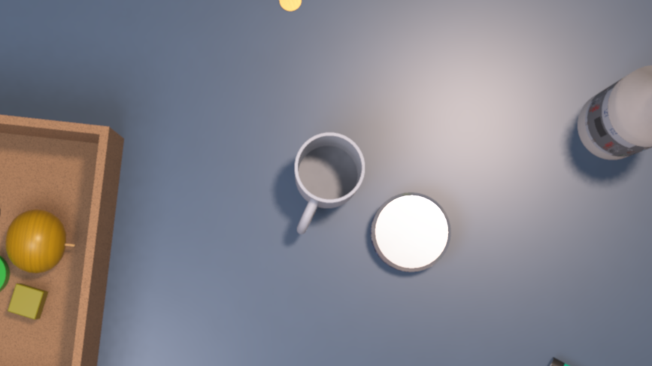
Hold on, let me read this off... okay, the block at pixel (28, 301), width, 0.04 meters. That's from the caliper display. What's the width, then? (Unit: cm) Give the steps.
Actual span ~ 4.0 cm, as given
No estimate is needed, so the answer is 4.0 cm.
